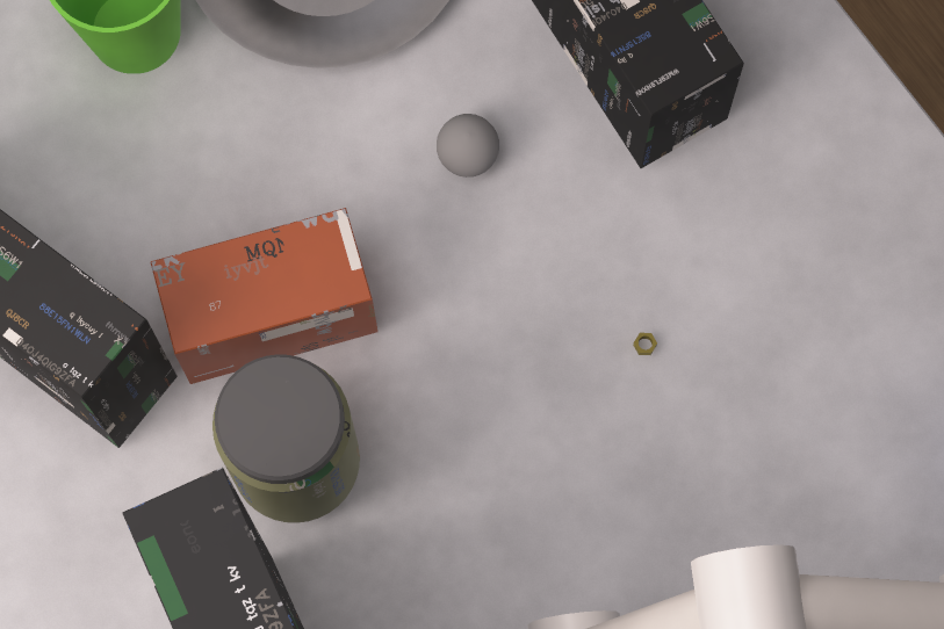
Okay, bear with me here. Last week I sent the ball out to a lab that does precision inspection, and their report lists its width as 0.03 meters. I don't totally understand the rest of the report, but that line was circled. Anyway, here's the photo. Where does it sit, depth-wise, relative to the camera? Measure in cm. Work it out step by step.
Physical span ≈ 3.0 cm (from the question)
Endpoints: (445, 167), (489, 123)
Apparent span = sqrt((489 - 445)^2 + (167 - 123)^2) = 62 px
Focal length ≈ 2400 px
Distance = focal length * physical span / apparent span = 2400 * 3.0 / 62 = 116.1 cm
